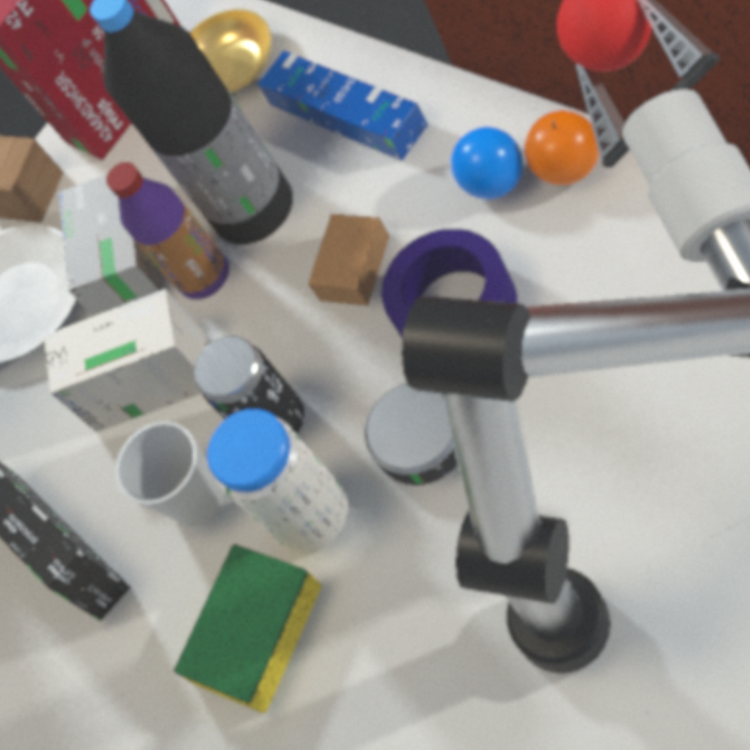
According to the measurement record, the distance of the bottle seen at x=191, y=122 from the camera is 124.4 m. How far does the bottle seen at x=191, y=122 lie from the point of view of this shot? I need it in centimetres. I think there's been a mix-up: it looks like 124.4 cm, not 124.4 m.
